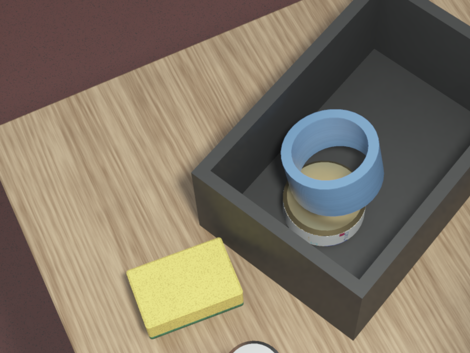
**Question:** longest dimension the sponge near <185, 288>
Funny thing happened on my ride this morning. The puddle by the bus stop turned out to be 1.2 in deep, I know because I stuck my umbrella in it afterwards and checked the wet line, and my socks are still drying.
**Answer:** Approximately 3.9 in.

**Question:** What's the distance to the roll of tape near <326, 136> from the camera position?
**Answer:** Approximately 42.3 in.

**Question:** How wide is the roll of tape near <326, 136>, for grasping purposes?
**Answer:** Approximately 3.7 in.

